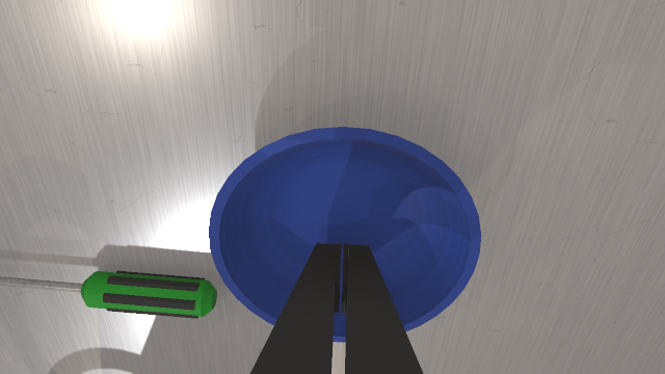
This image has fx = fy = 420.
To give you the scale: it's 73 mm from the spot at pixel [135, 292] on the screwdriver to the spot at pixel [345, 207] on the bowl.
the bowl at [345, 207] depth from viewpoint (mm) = 122
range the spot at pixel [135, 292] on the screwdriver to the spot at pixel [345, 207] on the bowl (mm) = 73
